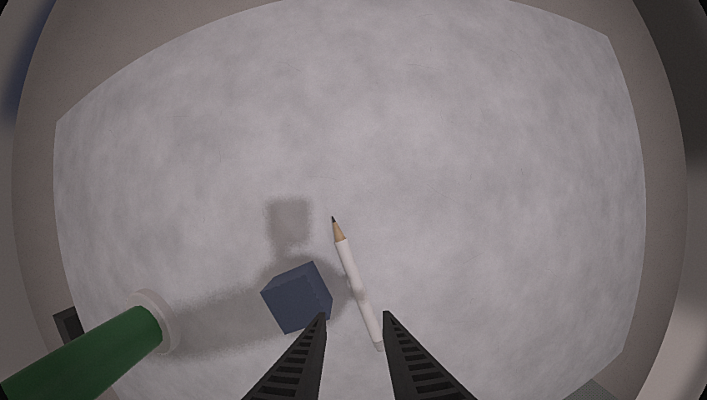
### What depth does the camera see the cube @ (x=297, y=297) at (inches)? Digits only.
7.2

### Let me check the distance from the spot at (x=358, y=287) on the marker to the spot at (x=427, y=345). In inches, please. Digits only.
4.4

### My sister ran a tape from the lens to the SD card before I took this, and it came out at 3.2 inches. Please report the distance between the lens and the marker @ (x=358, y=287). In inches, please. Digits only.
8.5

